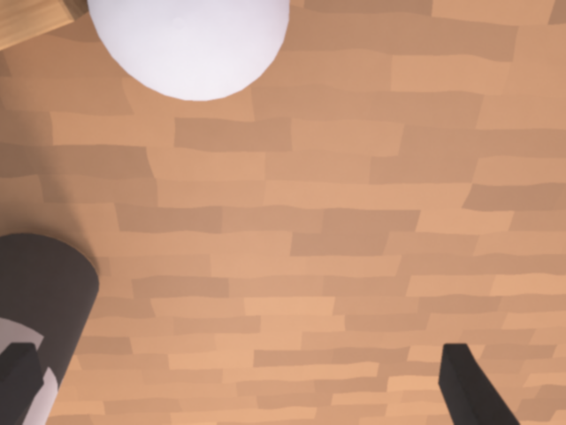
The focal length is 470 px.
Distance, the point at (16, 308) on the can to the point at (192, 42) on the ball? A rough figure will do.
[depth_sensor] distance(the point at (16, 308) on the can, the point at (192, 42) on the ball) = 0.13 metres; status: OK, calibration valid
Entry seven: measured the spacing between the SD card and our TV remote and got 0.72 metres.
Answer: 0.13 metres
